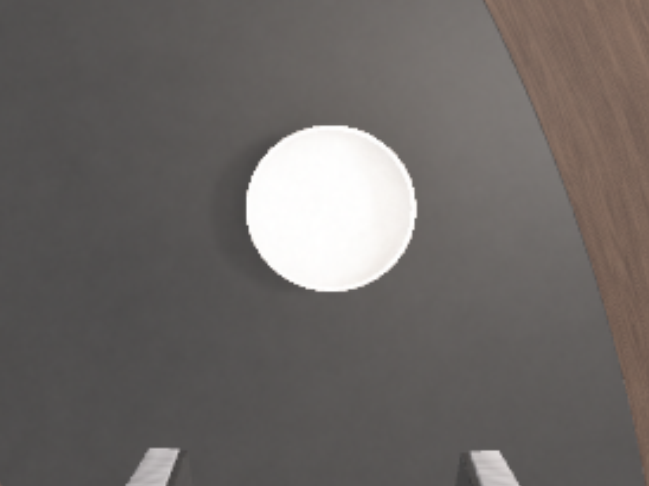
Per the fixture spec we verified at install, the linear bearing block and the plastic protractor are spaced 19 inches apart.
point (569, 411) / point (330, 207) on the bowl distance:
11.8 inches
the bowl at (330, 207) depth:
17.7 inches
